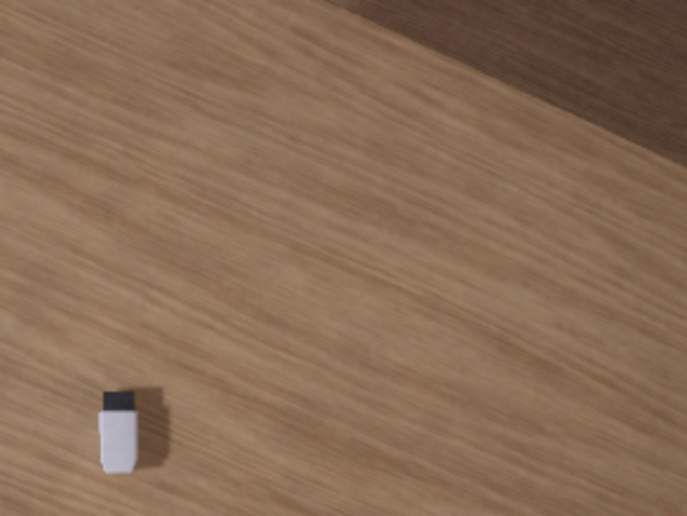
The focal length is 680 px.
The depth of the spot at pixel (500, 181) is 353 millimeters.
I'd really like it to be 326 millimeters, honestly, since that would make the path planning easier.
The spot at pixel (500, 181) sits 353 millimeters from the camera.
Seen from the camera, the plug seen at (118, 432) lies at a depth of 278 millimeters.
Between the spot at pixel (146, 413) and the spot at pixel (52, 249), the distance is 86 millimeters.
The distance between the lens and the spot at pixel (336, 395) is 315 millimeters.
